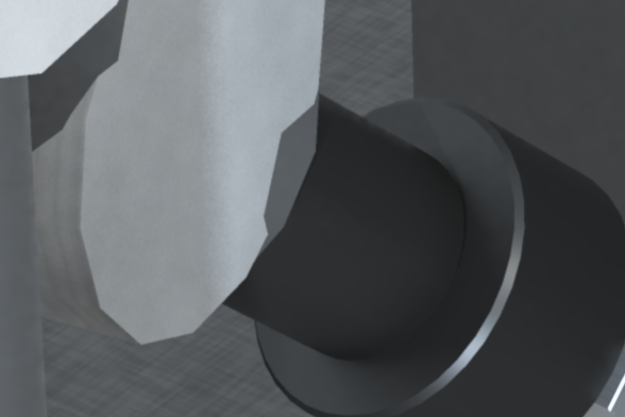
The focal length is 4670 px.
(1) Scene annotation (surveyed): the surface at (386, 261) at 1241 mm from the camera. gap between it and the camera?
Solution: 1241 mm
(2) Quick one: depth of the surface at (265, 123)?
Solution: 1174 mm
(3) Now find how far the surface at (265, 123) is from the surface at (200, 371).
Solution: 1878 mm
